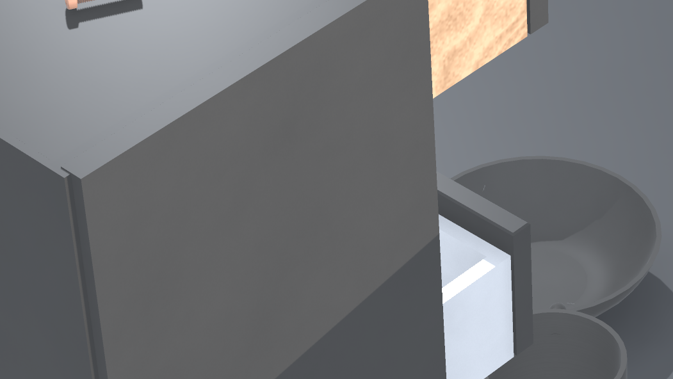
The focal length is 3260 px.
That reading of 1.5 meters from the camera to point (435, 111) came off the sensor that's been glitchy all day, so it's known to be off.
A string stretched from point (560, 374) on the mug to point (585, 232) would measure 0.2 meters.
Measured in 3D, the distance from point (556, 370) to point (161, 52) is 0.5 meters.
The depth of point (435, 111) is 2.1 meters.
